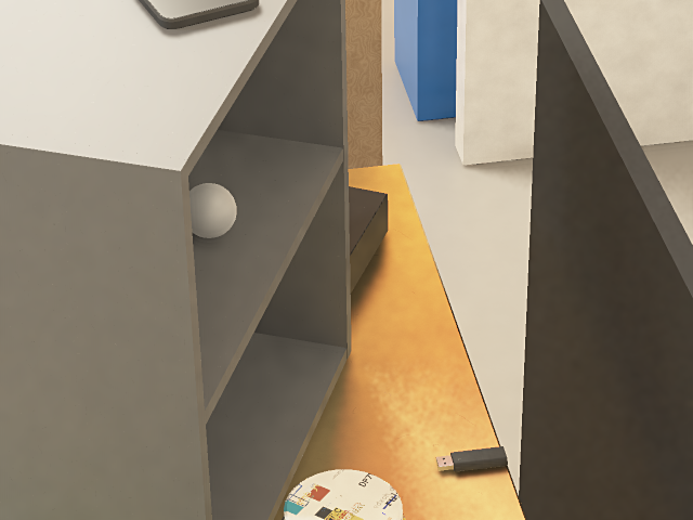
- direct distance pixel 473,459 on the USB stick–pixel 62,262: 0.45m
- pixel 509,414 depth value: 2.66m
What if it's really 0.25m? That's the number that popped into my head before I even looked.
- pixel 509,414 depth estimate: 2.66m
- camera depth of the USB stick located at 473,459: 1.67m
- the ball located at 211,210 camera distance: 1.54m
